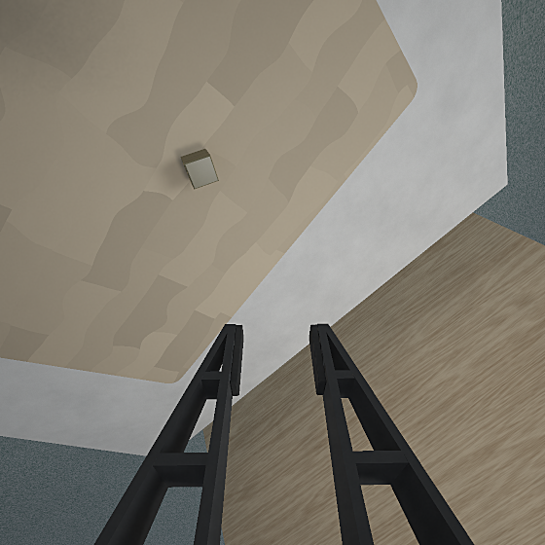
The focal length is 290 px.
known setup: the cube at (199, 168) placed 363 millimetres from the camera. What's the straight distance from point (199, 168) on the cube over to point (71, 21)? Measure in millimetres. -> roughly 172mm
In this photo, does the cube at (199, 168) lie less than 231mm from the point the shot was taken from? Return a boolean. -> false
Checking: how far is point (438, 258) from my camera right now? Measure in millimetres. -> roughly 854mm
